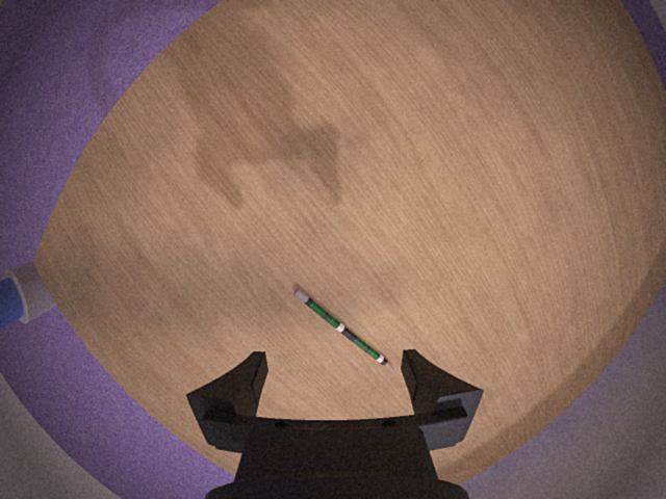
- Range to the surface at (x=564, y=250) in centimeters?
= 21.9
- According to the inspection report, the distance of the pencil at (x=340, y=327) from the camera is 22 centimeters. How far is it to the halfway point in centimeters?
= 11
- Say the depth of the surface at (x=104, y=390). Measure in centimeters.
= 112.3
